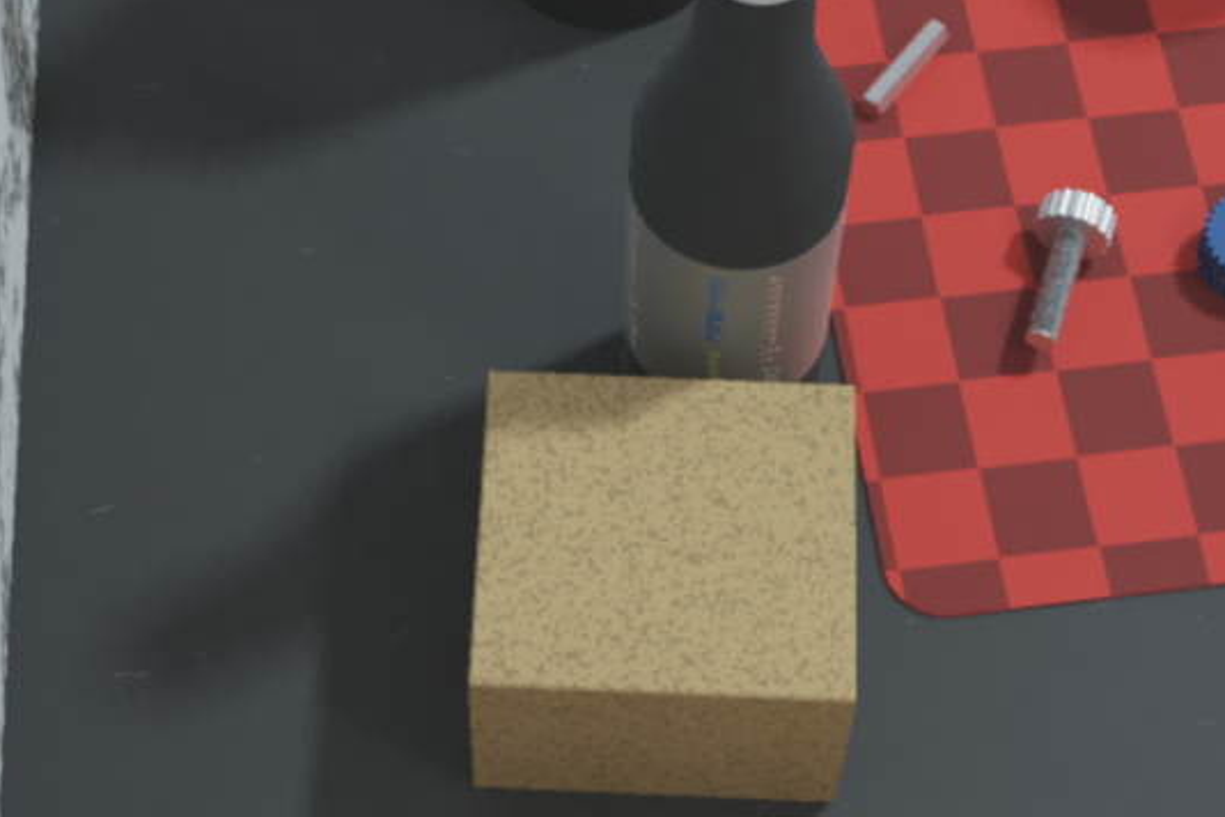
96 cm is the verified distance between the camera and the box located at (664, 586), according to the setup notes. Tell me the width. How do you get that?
Depth = 96.0 cm (from the question)
Edges: (475, 578), (853, 594)
Apparent span = √((853 - 475)² + (594 - 578)²) = 378 px
Focal length ≈ 3020 px
Real span = depth · apparent span / focal length = 96.0 · 378 / 3020 = 12.0 cm
